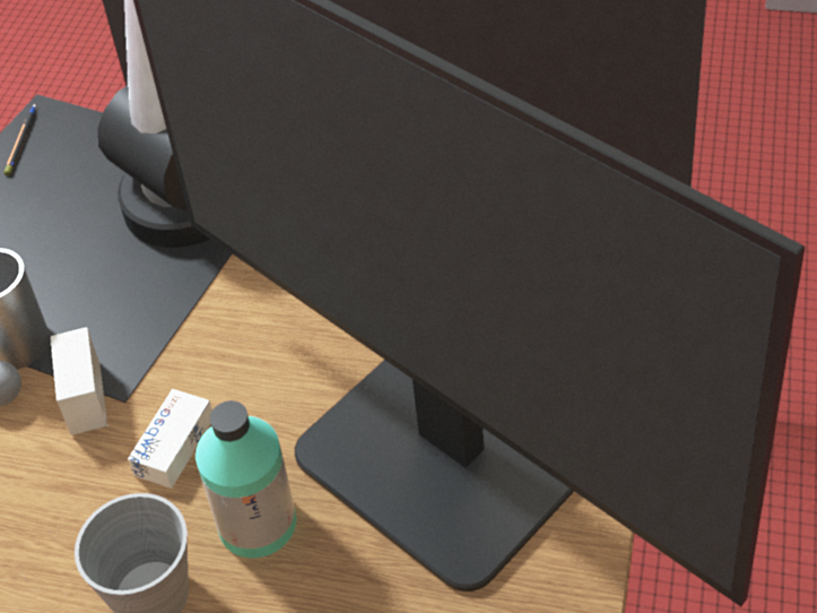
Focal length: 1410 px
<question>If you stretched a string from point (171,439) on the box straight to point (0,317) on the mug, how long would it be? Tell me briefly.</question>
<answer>Going straight from point (171,439) on the box to point (0,317) on the mug covers 20.3 cm.</answer>
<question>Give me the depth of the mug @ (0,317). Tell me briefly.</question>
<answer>The camera is separated from the mug @ (0,317) by 130.6 cm.</answer>
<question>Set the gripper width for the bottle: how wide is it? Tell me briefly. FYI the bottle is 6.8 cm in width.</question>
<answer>In reality, the bottle is 6.8 cm wide.</answer>
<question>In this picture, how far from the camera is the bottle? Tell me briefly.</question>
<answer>The z-distance from the camera to the bottle is 115.7 cm.</answer>
